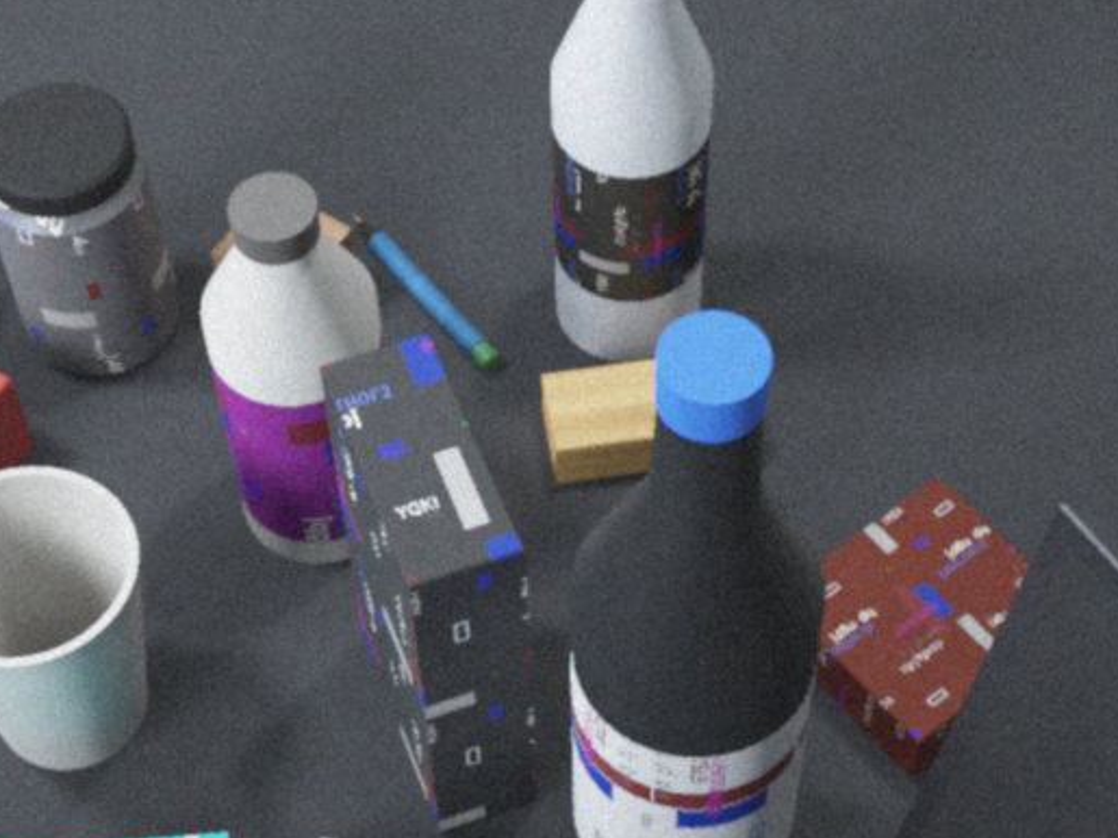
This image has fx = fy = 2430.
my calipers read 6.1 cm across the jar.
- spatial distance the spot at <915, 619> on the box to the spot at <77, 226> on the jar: 34.7 cm
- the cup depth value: 89.7 cm
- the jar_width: 6.1 cm
